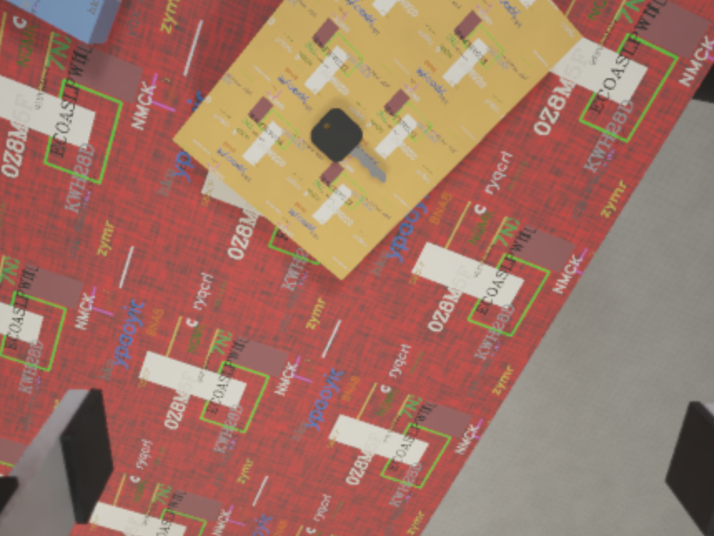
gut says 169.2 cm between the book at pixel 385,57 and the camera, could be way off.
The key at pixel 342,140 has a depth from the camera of 36.1 cm.
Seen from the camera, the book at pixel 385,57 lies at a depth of 34.8 cm.
